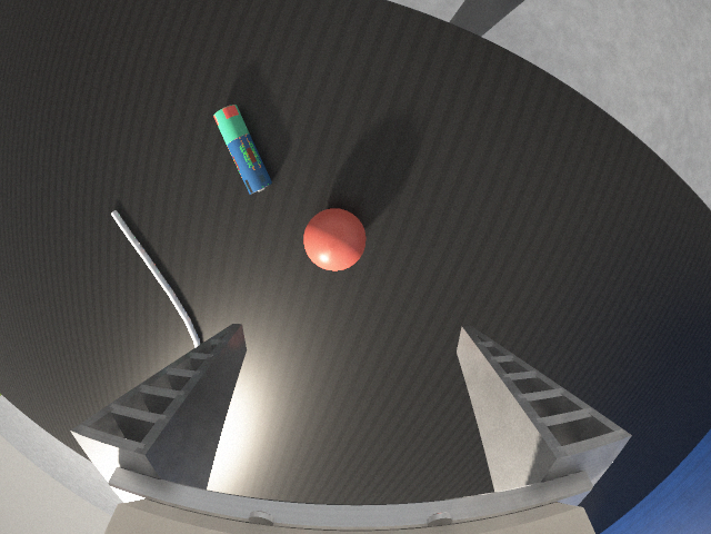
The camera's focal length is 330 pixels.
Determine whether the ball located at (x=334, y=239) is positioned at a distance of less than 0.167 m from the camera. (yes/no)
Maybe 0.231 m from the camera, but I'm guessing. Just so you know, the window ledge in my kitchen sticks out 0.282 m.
No.
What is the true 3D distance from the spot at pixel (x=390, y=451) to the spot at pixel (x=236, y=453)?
Just about 0.194 m.
